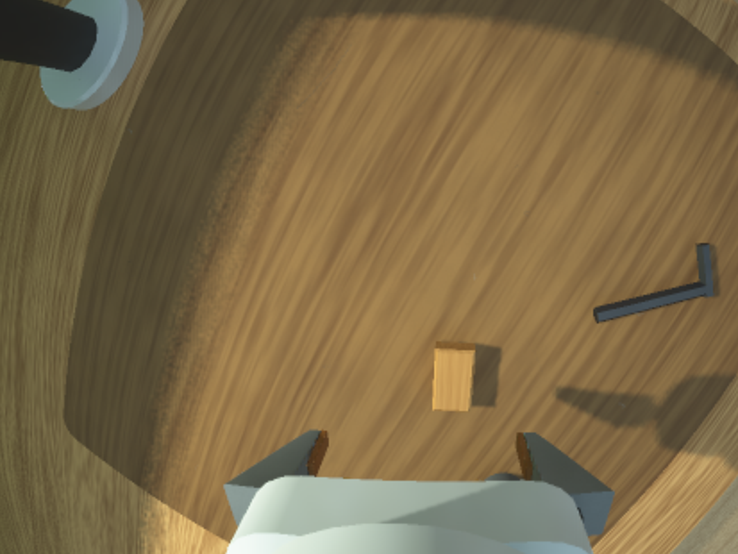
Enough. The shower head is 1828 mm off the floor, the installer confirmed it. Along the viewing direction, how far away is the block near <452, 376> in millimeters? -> 229
